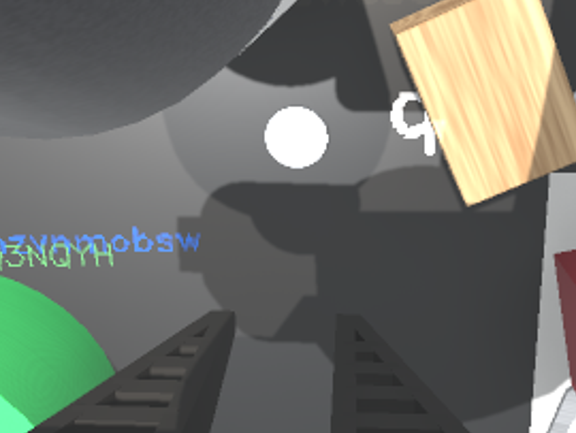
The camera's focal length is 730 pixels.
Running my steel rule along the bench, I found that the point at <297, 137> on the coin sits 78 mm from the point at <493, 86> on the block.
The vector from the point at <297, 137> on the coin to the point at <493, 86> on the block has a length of 78 mm.
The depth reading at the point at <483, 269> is 288 mm.
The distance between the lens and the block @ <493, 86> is 226 mm.
